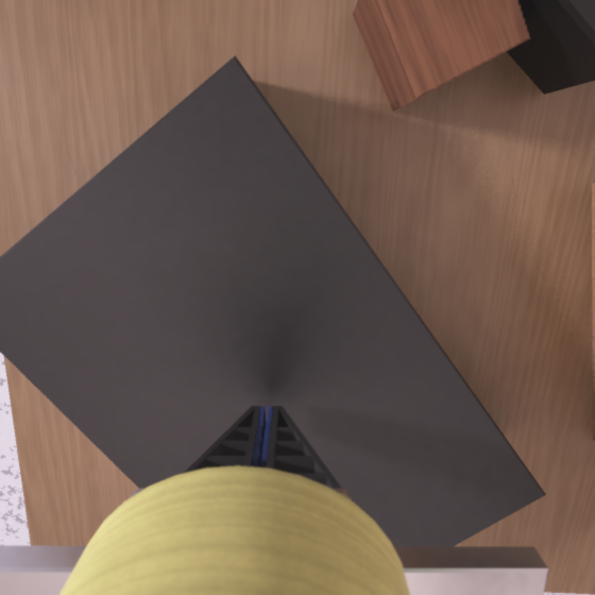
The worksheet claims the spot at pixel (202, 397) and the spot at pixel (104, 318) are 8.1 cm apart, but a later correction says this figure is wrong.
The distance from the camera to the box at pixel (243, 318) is 14.7 cm.
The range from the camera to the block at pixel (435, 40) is 12.8 cm.
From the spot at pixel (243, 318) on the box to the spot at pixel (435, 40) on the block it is 10 cm.
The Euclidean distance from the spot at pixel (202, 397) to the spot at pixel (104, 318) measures 4.2 cm.
